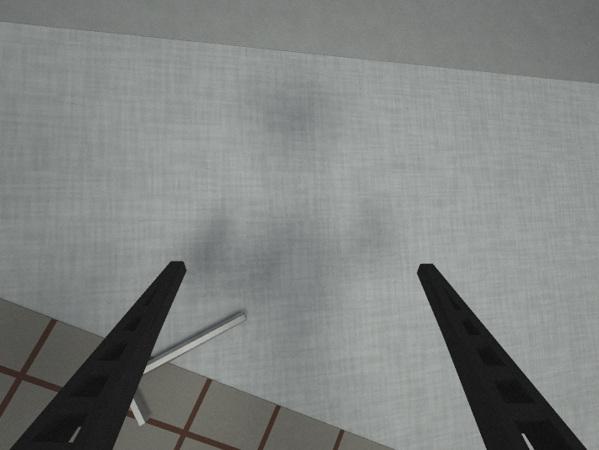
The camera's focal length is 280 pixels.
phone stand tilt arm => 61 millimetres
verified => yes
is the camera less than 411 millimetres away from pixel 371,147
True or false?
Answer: true
